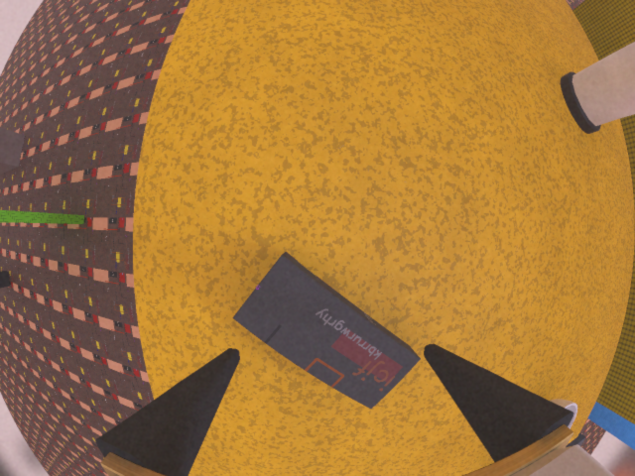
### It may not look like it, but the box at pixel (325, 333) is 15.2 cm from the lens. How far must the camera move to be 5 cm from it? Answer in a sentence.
It works out to 10.2 cm.

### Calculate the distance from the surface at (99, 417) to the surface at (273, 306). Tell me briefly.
Straight line: 194.5 cm.

